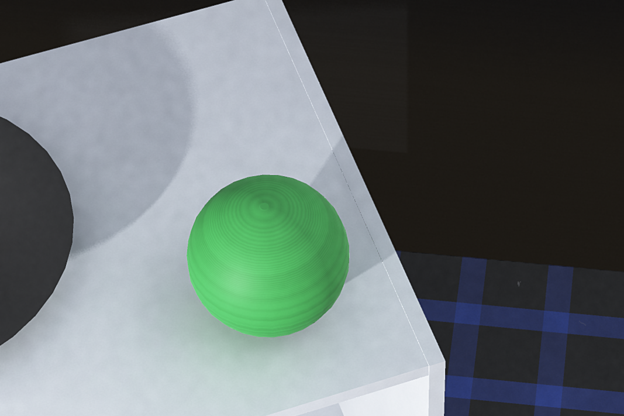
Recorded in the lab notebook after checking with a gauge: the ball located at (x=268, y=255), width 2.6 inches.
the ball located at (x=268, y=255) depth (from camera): 36.9 inches
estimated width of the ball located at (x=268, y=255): 2.6 inches
